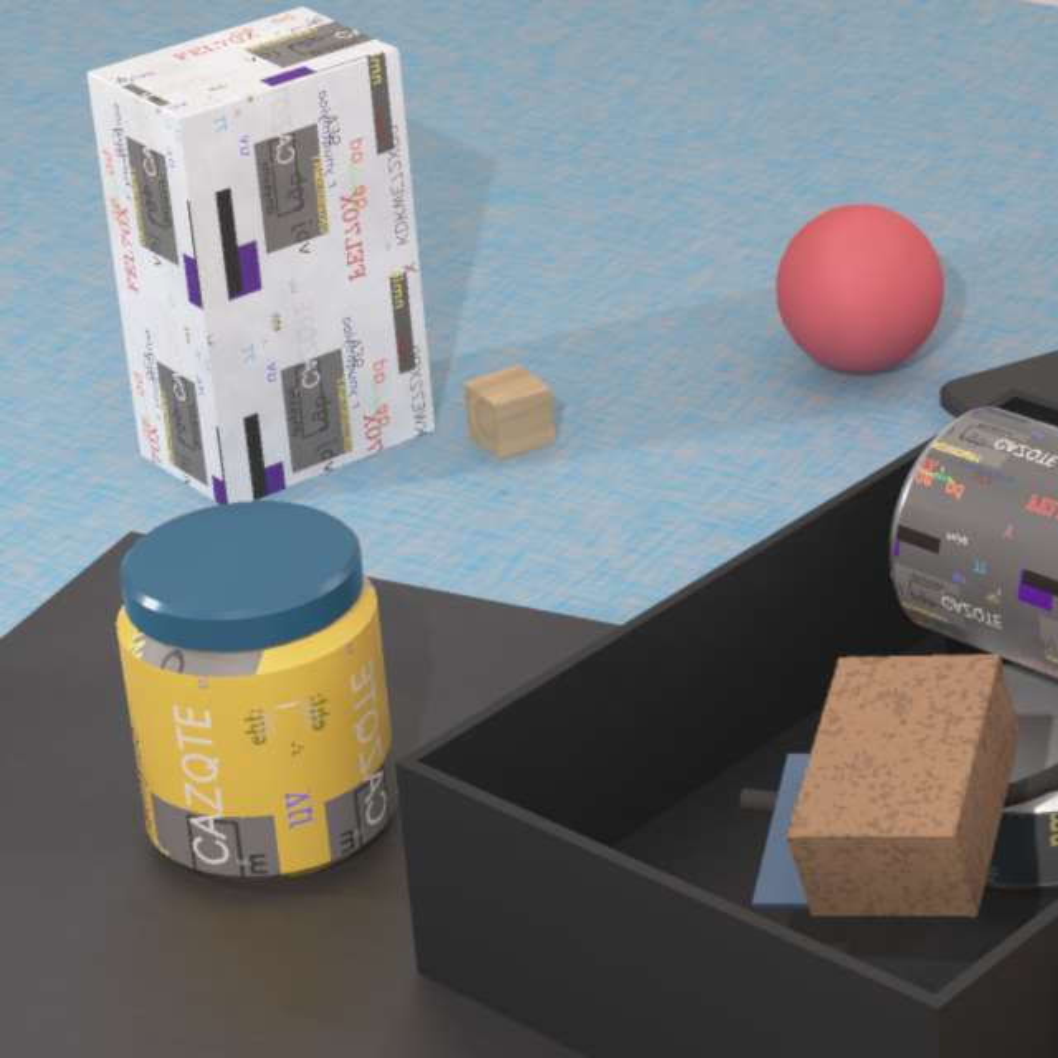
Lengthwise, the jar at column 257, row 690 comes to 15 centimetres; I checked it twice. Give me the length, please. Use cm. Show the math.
True size = 15.0 cm (as stated)
So the length is 15.0 cm.
